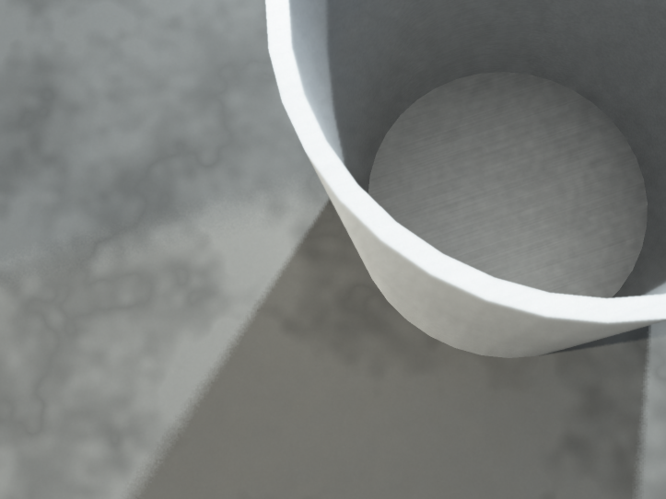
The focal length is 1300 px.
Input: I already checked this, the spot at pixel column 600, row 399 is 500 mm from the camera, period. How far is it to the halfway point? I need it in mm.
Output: 250 mm.
